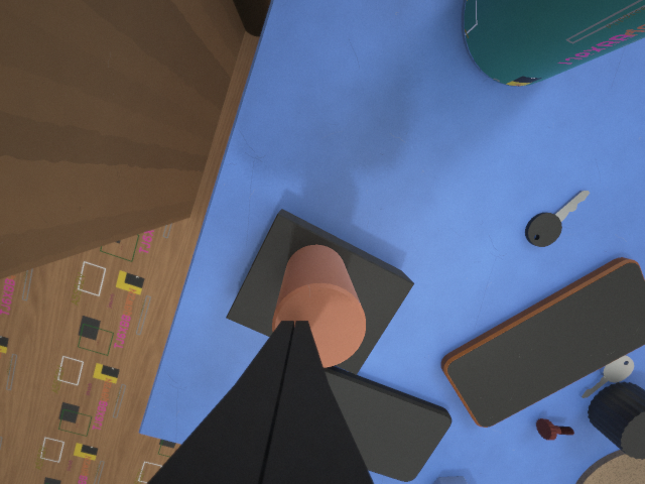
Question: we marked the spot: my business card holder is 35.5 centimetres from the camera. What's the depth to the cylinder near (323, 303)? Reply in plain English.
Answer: The z-distance from the camera to the cylinder near (323, 303) is 9.8 centimetres.

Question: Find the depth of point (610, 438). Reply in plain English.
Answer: Point (610, 438) sits 21.4 centimetres from the camera.

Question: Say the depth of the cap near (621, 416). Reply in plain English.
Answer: The range from the camera to the cap near (621, 416) is 20.5 centimetres.

